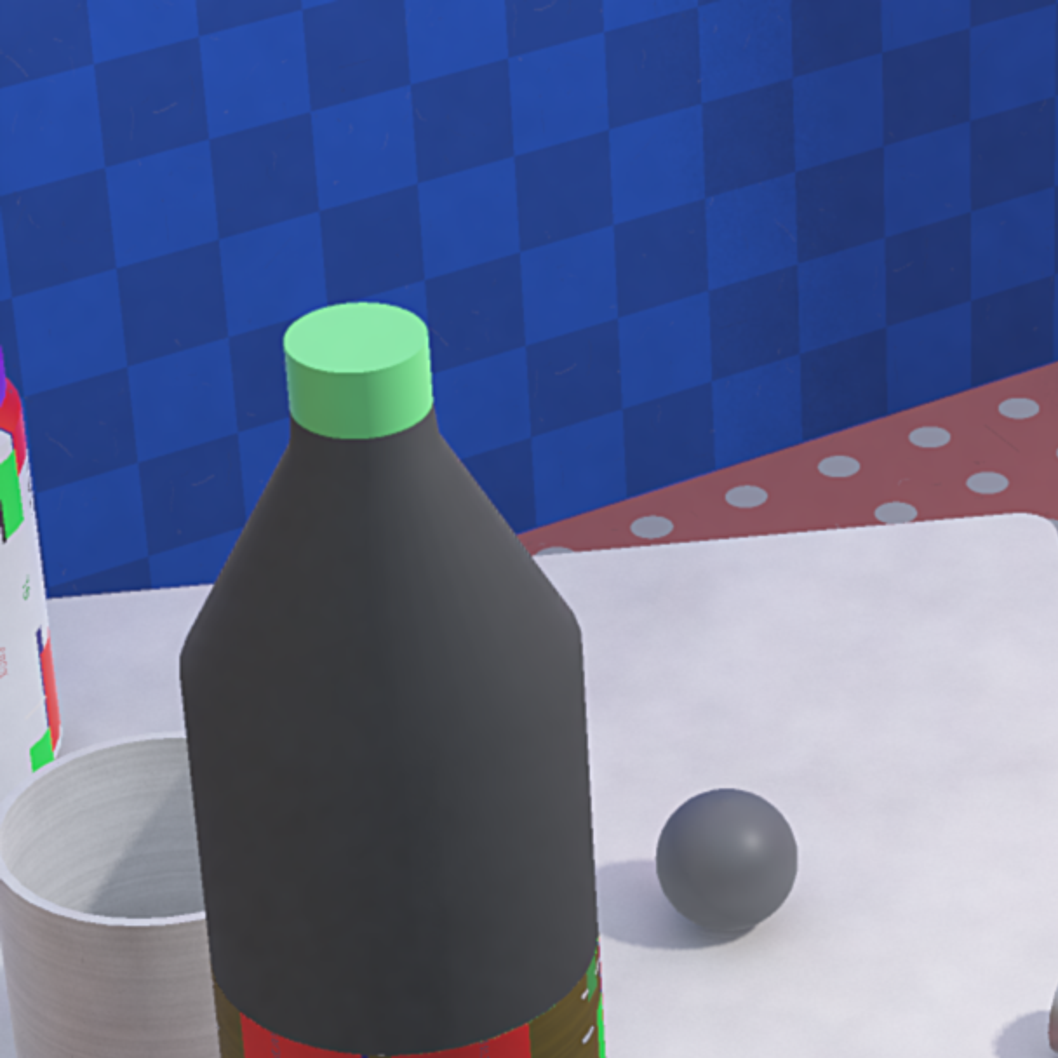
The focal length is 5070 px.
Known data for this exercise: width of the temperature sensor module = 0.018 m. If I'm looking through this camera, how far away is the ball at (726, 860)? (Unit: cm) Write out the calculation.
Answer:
Actual size ≈ 3.9 cm
Endpoints: (656, 859), (797, 859)
Apparent size = 797 − 656 = 141 px
Depth = focal length × actual size ÷ apparent size = 5070 × 3.9 ÷ 141 = 140.2 cm
